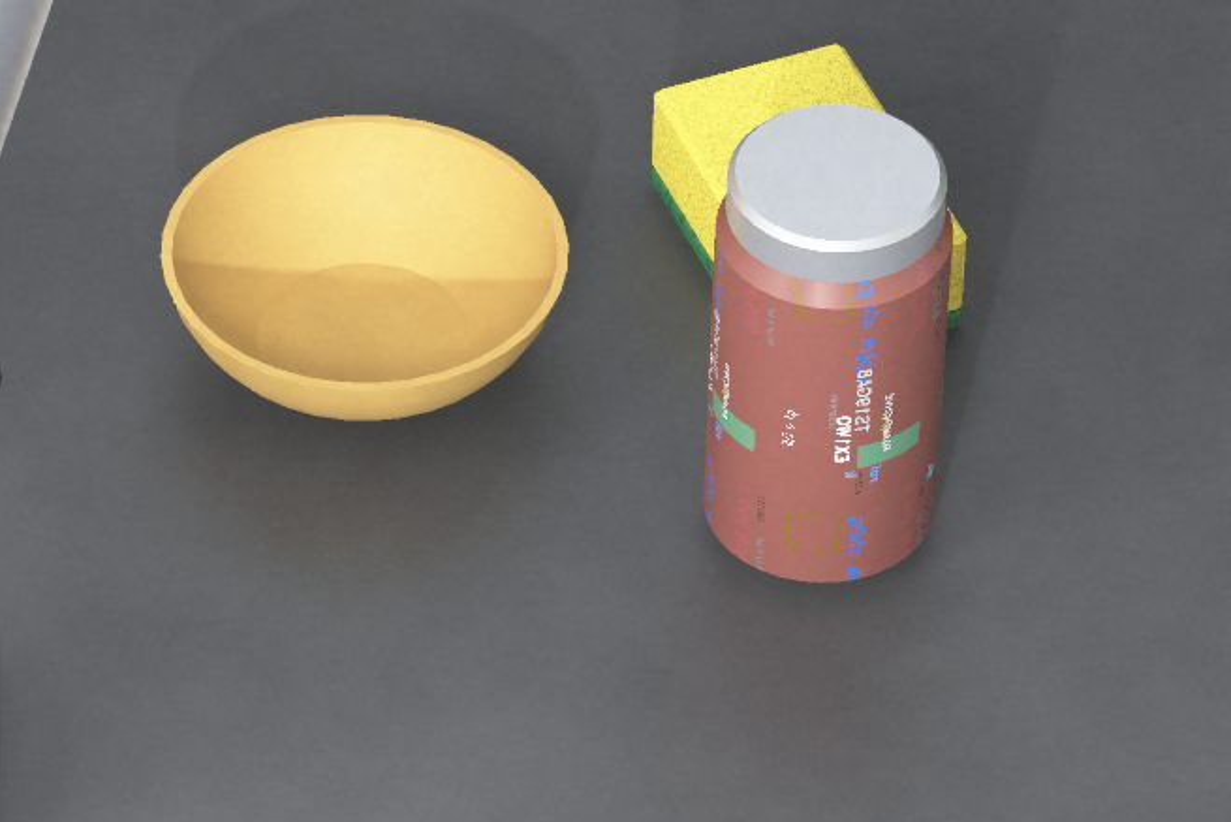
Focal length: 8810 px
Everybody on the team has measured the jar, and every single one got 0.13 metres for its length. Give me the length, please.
0.13 metres
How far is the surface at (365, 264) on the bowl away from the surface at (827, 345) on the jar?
0.19 metres
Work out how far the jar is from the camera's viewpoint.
2.27 metres
